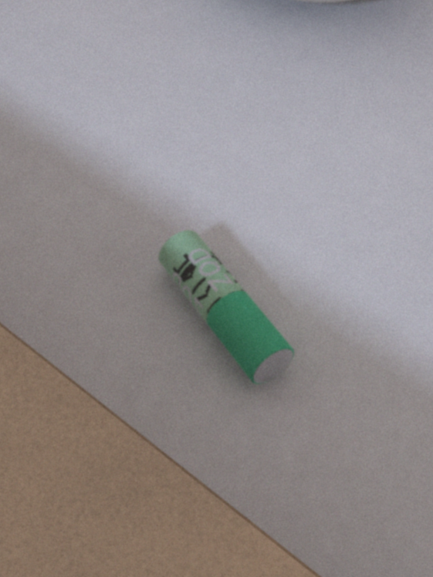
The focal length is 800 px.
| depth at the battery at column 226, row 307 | 22 cm |
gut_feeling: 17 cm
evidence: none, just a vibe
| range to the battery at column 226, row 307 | 22 cm |
